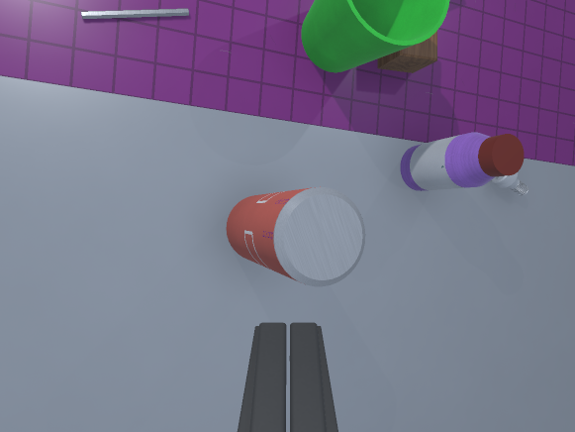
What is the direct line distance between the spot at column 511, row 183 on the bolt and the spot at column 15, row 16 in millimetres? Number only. 432
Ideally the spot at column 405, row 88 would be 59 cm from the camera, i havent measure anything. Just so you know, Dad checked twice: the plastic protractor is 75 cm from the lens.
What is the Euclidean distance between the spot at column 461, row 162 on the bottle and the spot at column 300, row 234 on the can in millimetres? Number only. 170
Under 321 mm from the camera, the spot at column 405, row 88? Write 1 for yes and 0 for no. 0
